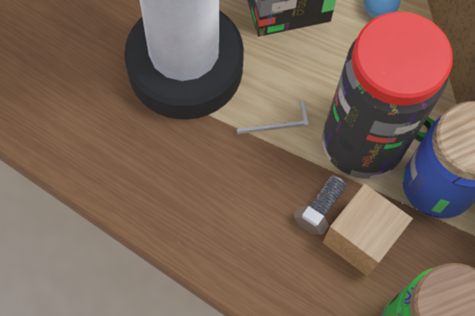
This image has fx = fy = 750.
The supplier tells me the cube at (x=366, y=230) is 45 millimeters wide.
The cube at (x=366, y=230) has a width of 45 millimeters.
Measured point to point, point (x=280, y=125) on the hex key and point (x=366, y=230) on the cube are 129 millimeters apart.
